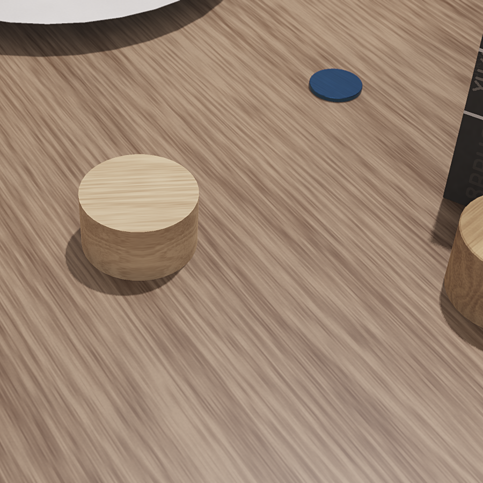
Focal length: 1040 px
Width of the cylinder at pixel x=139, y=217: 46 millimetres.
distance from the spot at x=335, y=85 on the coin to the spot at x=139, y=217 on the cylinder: 157 millimetres
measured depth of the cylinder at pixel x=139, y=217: 399 millimetres
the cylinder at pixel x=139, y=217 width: 46 millimetres
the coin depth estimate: 506 millimetres
